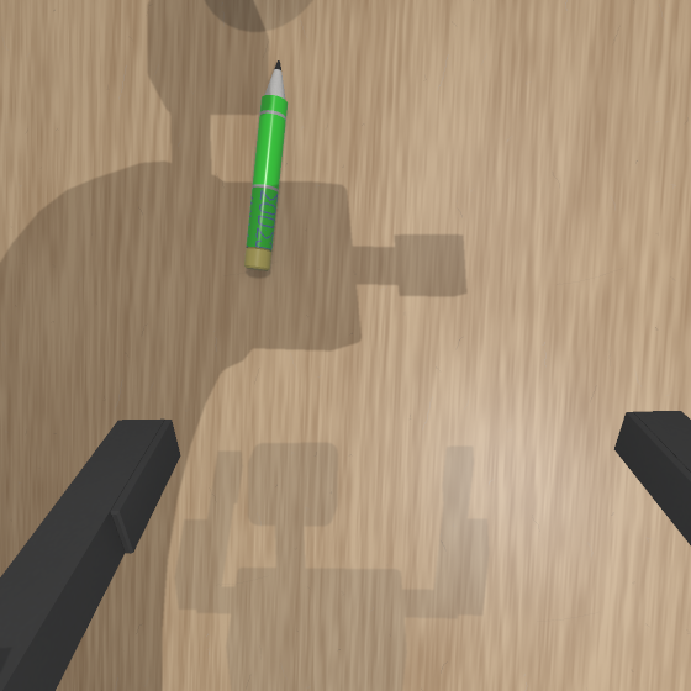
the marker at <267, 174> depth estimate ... 22.9 cm.
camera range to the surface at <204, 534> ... 25.6 cm.
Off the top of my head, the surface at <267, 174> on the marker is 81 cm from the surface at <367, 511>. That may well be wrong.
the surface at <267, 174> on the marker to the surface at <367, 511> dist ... 18.5 cm.
